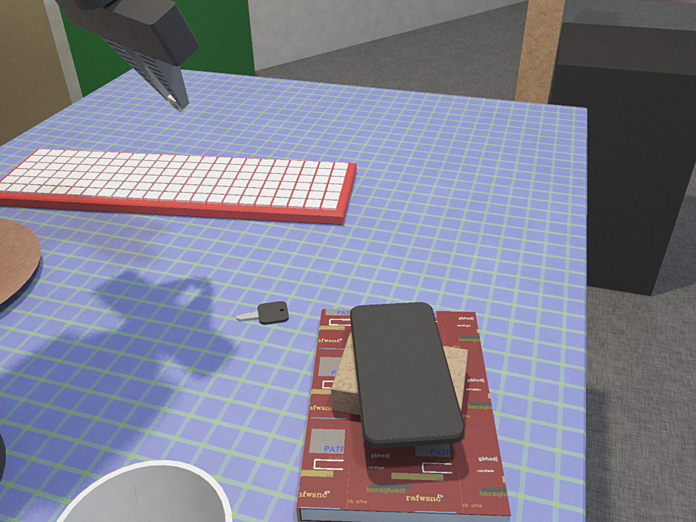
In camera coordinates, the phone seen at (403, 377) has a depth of 46.1 cm.
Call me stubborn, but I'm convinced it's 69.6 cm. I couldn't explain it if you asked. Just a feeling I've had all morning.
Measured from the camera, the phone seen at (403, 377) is 46.1 cm away.
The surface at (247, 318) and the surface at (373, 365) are 16.4 cm apart.
